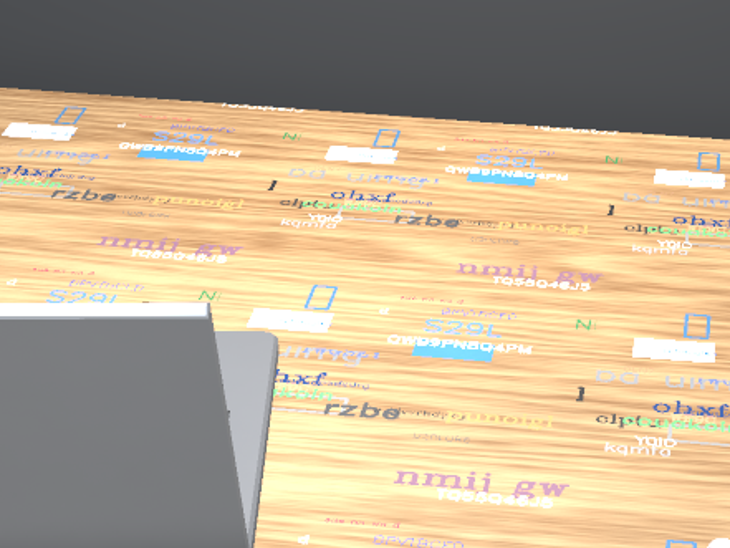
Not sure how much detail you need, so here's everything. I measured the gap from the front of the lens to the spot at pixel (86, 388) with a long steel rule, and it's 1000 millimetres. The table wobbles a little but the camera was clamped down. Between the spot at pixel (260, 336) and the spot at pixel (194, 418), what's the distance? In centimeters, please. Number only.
34.6
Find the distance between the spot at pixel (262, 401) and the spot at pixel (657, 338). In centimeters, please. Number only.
30.1
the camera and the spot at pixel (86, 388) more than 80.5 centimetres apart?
yes
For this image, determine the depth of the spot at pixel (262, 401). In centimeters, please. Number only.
128.9
